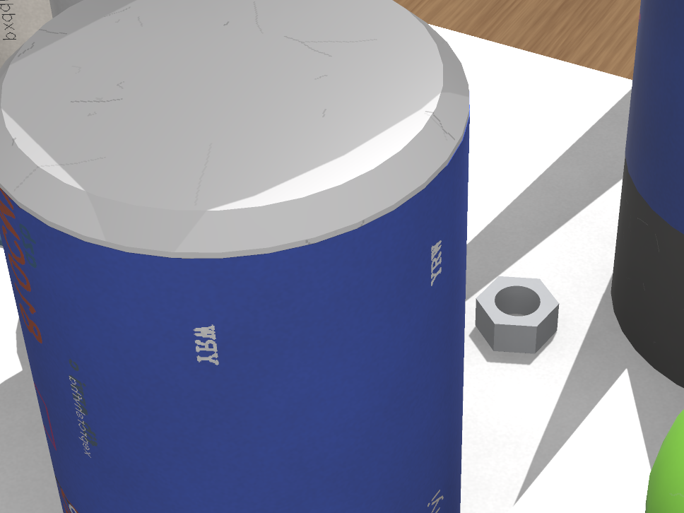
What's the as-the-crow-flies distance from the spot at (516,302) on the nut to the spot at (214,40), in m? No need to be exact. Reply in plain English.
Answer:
Measured point to point, the spot at (516,302) on the nut and the spot at (214,40) are 0.13 meters apart.
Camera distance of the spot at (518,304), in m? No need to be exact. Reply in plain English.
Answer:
The spot at (518,304) is at a depth of 0.35 meters.
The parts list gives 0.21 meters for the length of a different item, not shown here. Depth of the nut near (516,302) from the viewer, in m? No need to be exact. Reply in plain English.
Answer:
Relative to the camera, the nut near (516,302) sits at a depth of 0.35 meters.
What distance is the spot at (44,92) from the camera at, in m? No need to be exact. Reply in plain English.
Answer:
The camera depth at the spot at (44,92) is 0.23 meters.
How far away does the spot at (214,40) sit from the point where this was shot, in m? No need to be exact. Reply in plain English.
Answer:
Along the camera's viewing axis, the spot at (214,40) is 0.24 meters out.
